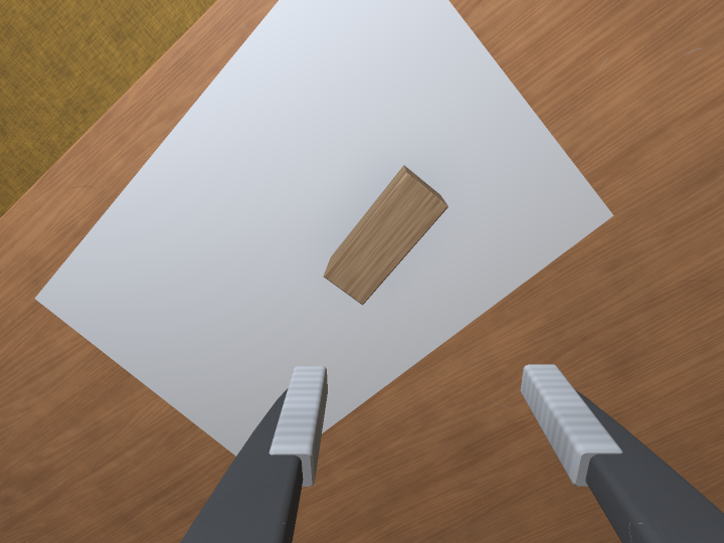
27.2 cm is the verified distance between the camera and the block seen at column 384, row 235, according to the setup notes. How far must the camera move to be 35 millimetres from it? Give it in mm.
237 millimetres
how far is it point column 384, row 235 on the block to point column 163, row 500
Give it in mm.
379 millimetres
